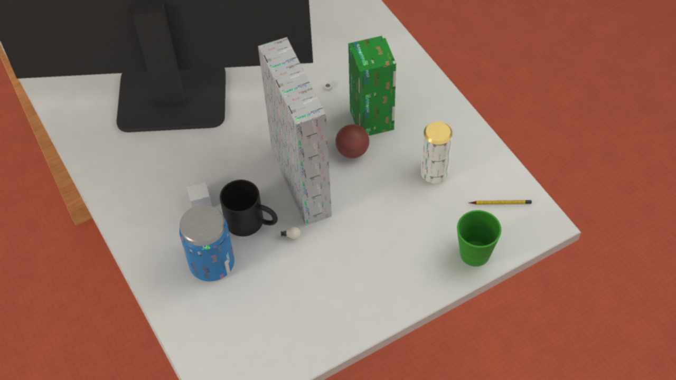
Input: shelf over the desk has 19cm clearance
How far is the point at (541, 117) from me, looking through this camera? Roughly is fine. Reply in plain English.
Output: It's about 299cm away.
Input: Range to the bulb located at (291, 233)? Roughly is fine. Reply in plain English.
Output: Somewhere near 189cm.
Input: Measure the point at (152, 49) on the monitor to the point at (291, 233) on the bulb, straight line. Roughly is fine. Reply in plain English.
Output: Roughly 44cm.
